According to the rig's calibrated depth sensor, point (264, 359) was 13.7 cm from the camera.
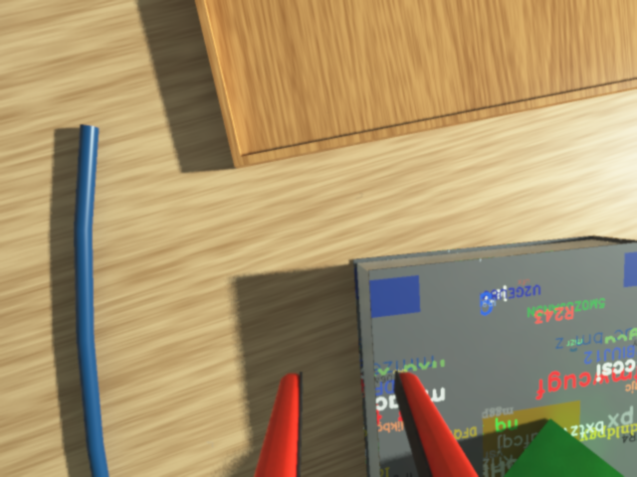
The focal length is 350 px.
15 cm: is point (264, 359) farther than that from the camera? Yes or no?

No

